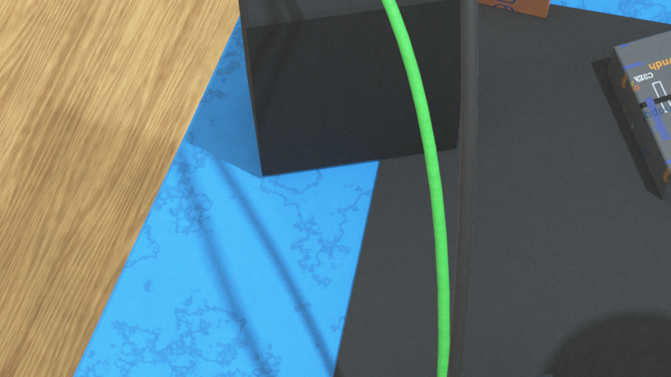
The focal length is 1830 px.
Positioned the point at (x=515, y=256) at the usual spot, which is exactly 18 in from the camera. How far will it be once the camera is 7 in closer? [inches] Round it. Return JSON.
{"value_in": 11}
